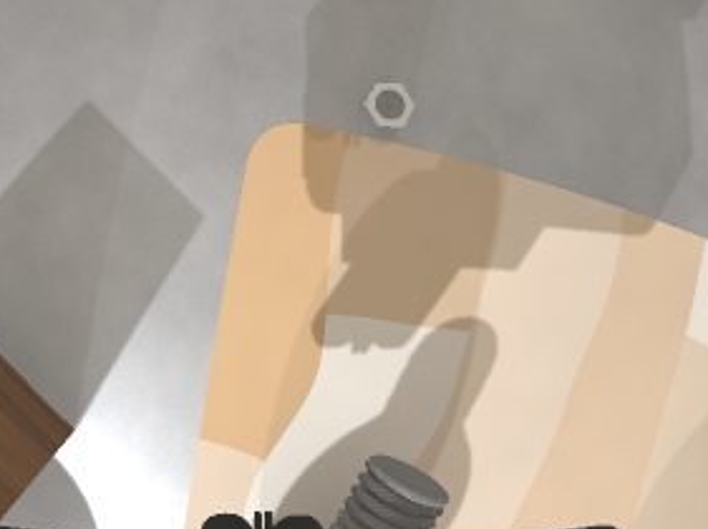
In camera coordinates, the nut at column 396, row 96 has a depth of 0.164 m.
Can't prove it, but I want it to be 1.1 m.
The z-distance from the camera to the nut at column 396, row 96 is 0.164 m.
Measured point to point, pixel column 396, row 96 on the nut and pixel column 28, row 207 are 0.113 m apart.
